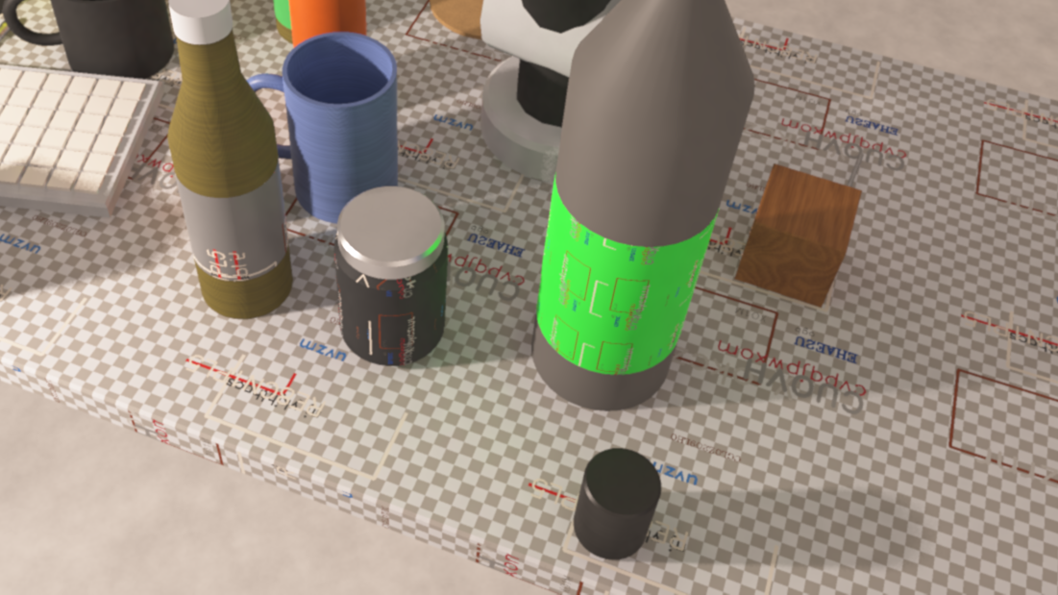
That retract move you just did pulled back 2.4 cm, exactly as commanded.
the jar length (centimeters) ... 11
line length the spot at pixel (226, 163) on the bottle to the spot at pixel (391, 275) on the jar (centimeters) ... 11
